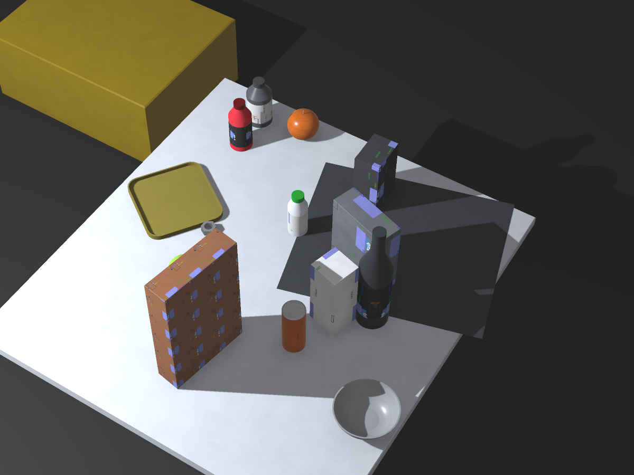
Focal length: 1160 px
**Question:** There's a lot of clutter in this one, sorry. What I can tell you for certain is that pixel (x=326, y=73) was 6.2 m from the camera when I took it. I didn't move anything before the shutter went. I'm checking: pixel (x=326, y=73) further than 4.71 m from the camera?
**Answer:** yes

